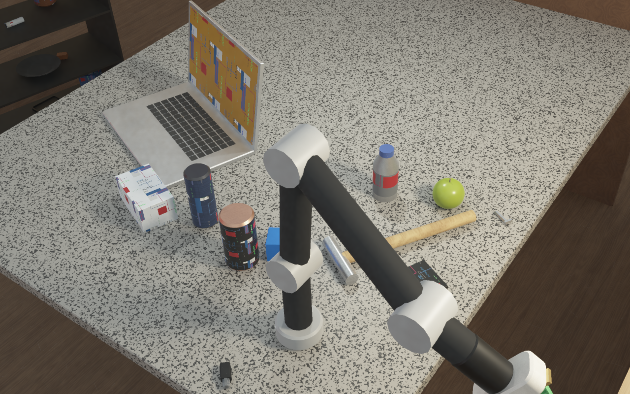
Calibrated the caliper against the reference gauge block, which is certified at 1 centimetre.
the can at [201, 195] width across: 5 centimetres.
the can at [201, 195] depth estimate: 141 centimetres.
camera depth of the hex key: 146 centimetres.
